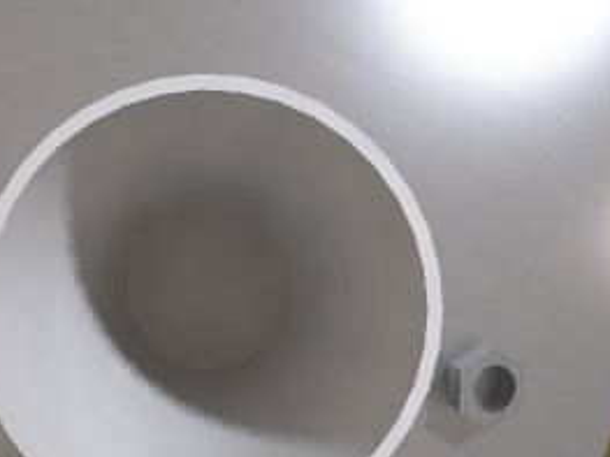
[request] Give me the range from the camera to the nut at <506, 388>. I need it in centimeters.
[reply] 23.7 cm
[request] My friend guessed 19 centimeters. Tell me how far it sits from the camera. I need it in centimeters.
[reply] 23.7 cm
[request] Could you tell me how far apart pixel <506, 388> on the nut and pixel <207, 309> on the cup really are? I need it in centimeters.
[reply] 11.3 cm
